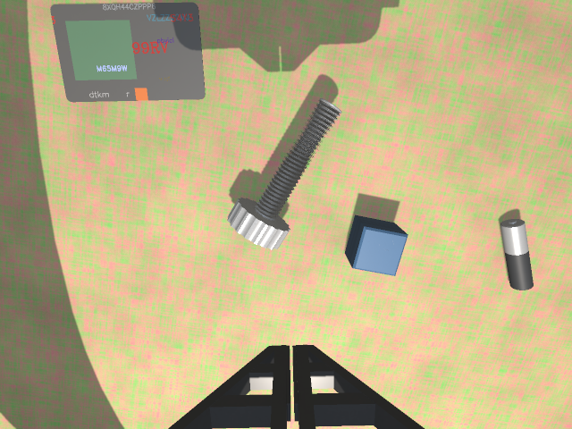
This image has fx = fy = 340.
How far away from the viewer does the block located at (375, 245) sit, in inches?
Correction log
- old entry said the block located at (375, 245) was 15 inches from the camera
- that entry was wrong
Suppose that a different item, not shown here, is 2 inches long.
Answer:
About 8.5 inches from the camera.
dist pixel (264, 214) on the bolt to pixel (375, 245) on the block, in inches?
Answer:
Roughly 2.8 inches.
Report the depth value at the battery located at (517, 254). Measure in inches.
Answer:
9.3 inches, roughly.
